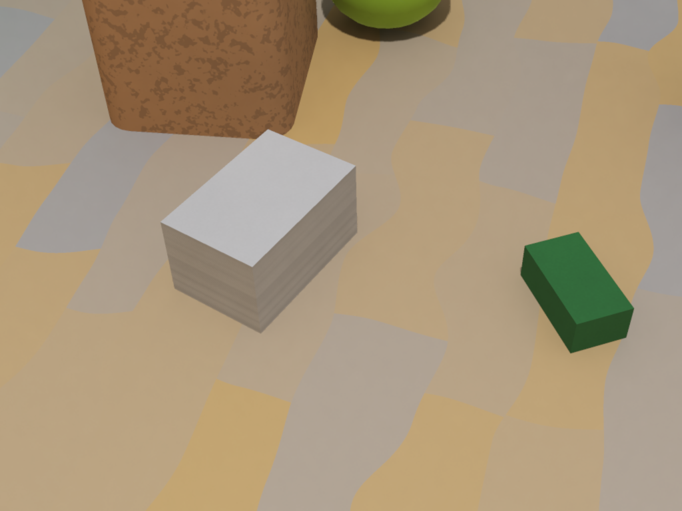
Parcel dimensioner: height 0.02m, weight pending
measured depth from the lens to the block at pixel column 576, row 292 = 0.33m
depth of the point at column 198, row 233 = 0.33m
